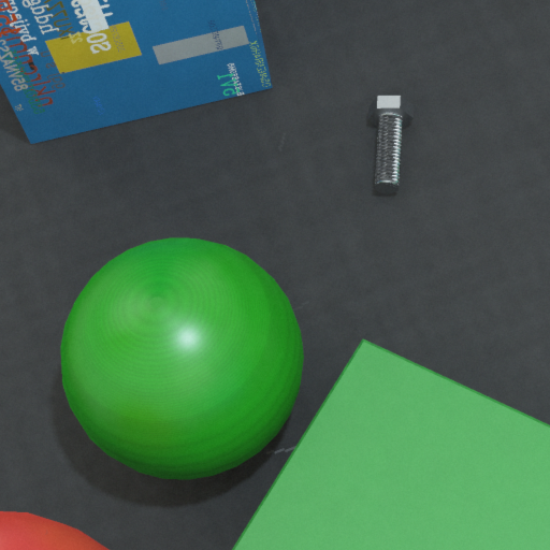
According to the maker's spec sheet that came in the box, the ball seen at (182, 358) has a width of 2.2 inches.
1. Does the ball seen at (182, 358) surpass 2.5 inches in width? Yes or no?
no
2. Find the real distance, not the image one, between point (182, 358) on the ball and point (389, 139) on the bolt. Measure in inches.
4.1
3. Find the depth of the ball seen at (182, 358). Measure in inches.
19
